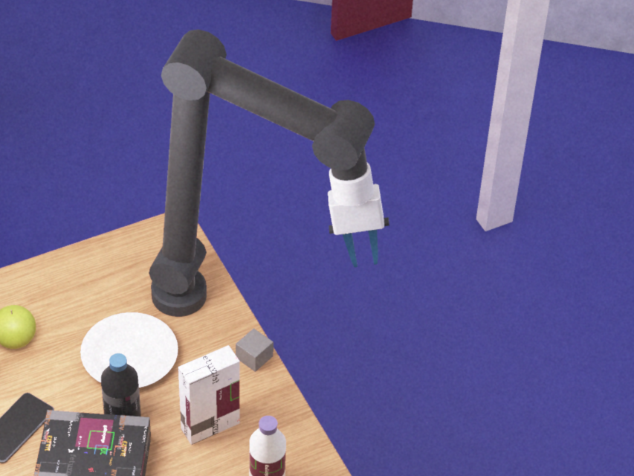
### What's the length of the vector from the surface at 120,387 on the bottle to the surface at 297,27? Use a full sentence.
The direct distance between the surface at 120,387 on the bottle and the surface at 297,27 works out to 2.19 meters.

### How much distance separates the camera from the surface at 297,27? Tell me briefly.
The surface at 297,27 sits 5 meters from the camera.

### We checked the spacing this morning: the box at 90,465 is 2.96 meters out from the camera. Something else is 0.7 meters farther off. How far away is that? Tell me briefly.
It works out to 3.66 meters.

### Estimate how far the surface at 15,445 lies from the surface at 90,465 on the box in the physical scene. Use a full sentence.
As the crow flies, the surface at 90,465 on the box to the surface at 15,445 is 0.17 meters.

